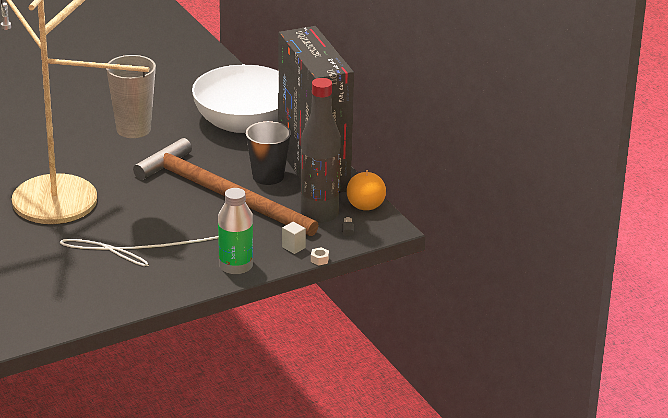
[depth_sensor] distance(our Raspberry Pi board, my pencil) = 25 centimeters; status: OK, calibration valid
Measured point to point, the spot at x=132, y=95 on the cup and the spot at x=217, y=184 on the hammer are 25 centimeters apart.
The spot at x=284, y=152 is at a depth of 300 centimeters.
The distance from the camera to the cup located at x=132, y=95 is 281 centimeters.
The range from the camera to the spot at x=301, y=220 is 290 centimeters.
